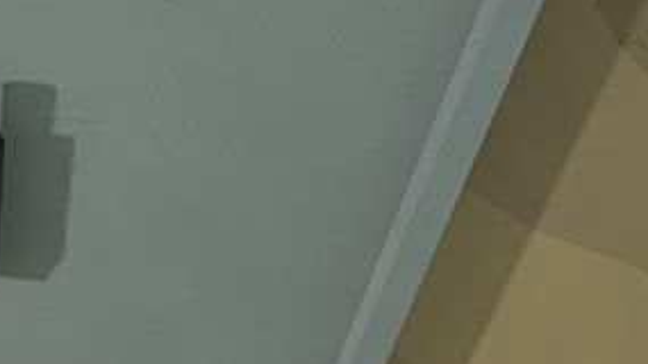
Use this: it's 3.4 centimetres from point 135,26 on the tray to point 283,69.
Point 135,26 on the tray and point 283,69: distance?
3.4 centimetres

